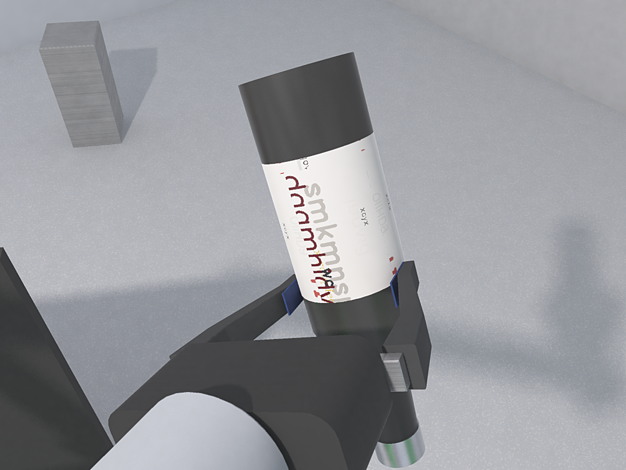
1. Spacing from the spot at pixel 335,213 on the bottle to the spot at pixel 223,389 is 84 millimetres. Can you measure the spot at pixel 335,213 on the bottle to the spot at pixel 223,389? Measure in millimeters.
84 millimetres
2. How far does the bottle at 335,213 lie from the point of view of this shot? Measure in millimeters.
~210 millimetres
